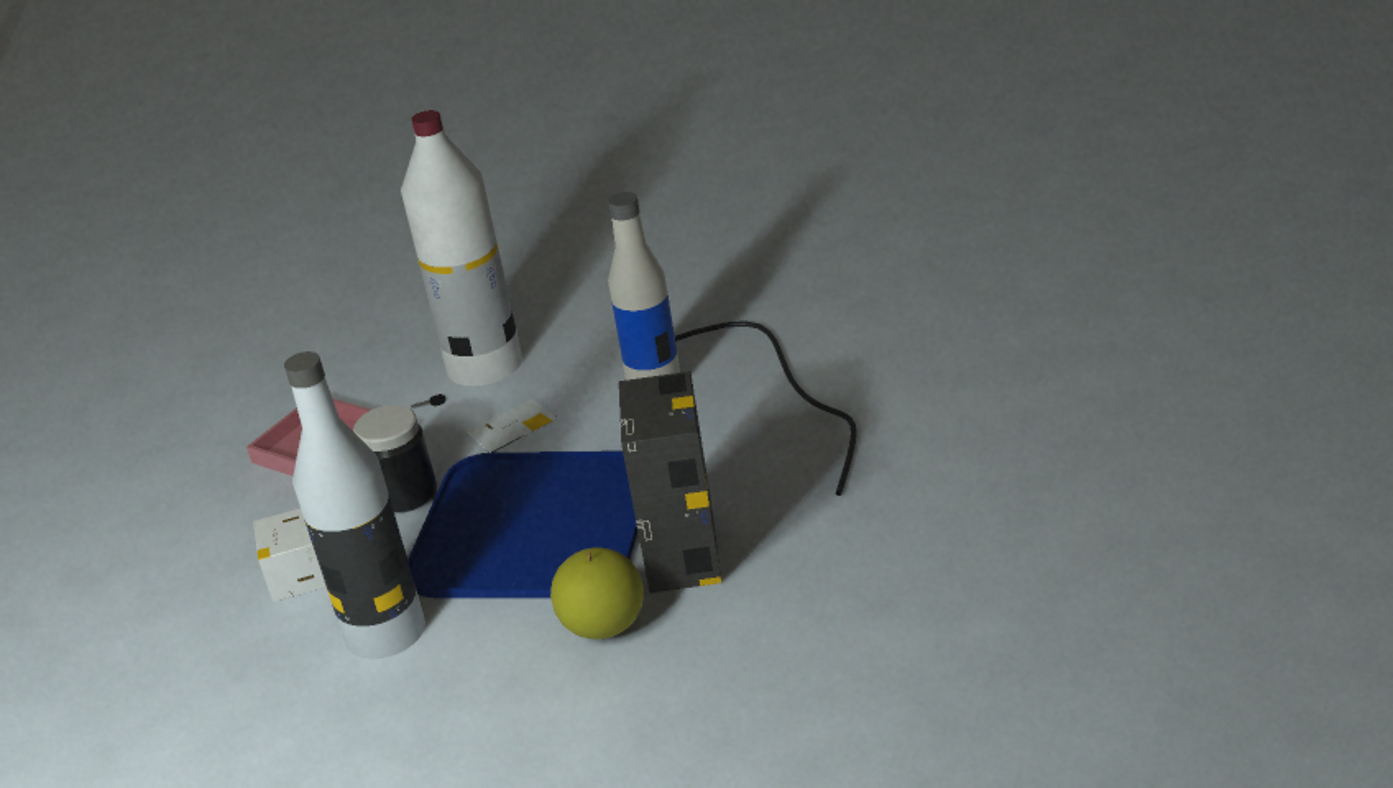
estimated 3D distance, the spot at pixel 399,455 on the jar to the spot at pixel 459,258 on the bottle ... 0.8 feet
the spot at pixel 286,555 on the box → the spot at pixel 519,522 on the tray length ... 0.7 feet
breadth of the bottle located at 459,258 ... 0.3 feet
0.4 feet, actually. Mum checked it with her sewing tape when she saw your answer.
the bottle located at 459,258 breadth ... 0.4 feet
